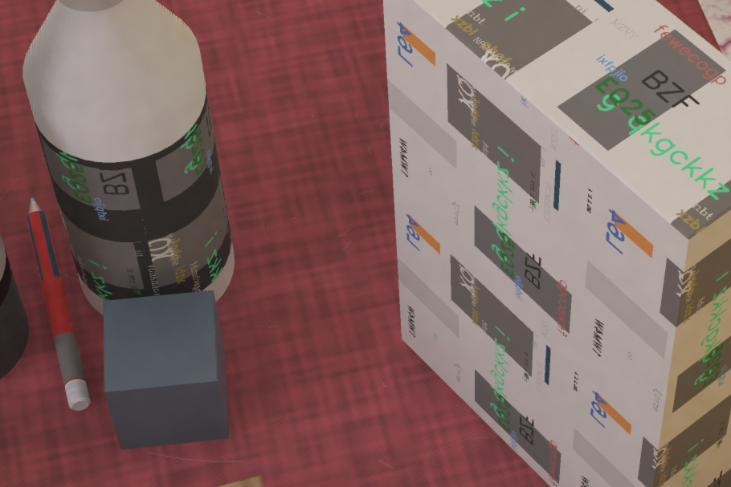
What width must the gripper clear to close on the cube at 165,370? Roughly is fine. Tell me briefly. Roughly 0.05 m.
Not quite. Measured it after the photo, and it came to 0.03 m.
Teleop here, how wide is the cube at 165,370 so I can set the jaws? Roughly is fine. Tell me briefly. I'll go with the given 0.03 m.
